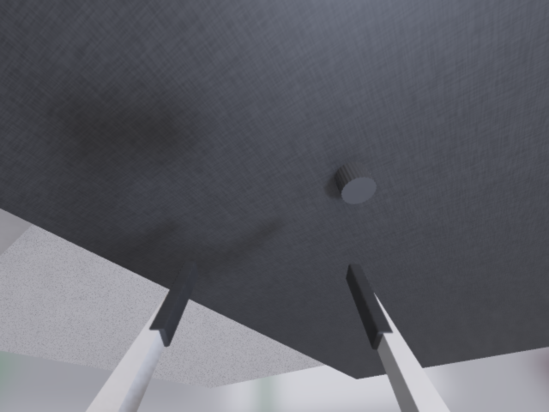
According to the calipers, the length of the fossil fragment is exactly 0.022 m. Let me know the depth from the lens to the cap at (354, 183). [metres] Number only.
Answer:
0.176
